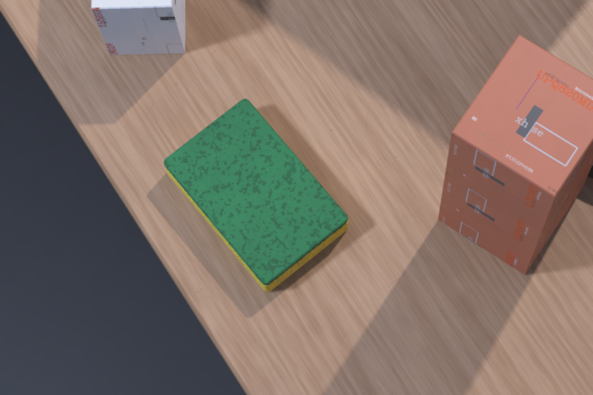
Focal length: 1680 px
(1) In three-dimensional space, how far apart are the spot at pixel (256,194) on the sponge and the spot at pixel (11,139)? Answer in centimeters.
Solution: 101.3 cm
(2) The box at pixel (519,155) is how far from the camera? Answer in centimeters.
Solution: 97 cm
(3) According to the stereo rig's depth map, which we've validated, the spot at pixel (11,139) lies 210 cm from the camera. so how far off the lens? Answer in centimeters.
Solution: 210 cm
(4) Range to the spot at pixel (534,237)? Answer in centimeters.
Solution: 105.6 cm
